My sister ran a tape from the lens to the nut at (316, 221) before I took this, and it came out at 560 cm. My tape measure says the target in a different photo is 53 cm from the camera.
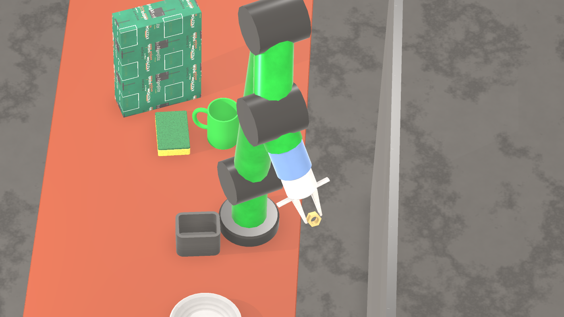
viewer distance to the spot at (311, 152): 753 cm
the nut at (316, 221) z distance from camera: 560 cm
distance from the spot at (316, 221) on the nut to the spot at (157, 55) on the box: 82 cm
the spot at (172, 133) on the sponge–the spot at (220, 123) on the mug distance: 15 cm
